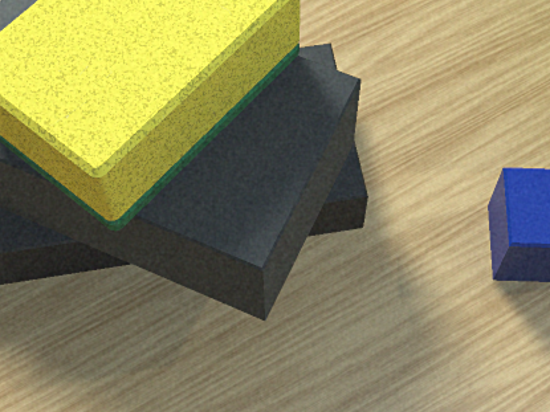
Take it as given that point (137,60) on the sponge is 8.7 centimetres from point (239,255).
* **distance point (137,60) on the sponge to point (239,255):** 8.7 centimetres
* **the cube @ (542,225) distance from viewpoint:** 45.7 centimetres
